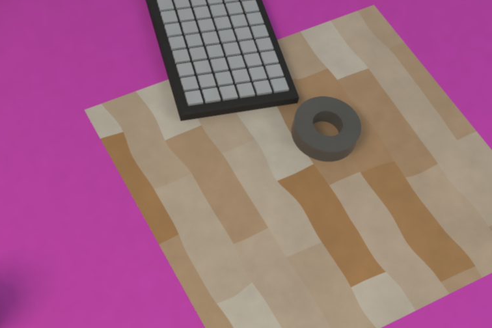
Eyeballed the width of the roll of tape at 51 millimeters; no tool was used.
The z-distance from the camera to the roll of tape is 935 millimeters.
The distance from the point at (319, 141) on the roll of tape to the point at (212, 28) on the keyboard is 182 millimeters.
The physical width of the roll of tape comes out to 69 millimeters.
